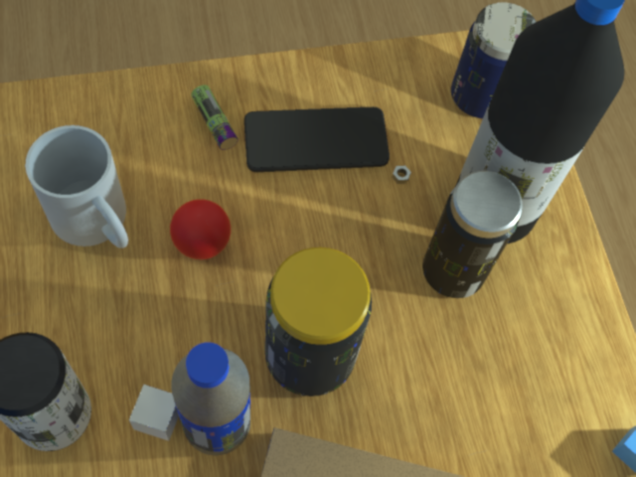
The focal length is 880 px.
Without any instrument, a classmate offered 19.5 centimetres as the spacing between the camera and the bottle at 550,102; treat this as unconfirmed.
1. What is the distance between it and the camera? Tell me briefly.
The distance between the lens and the bottle at 550,102 is 65.7 centimetres.
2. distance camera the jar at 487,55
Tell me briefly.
The jar at 487,55 sits 84.3 centimetres from the camera.
